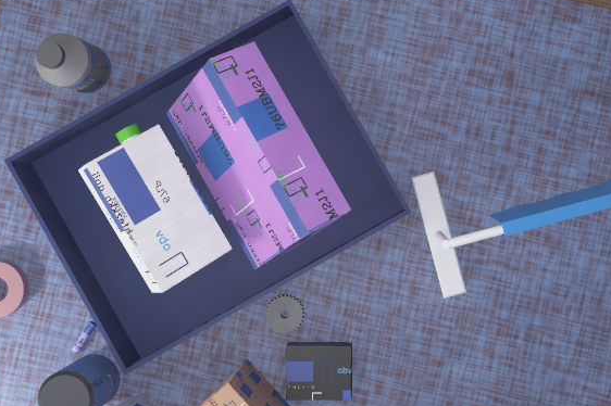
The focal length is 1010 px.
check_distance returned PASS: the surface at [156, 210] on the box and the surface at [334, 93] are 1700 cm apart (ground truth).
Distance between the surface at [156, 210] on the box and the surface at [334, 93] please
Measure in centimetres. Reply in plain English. 1700 cm can't be right. It looks like about 27.9 cm.
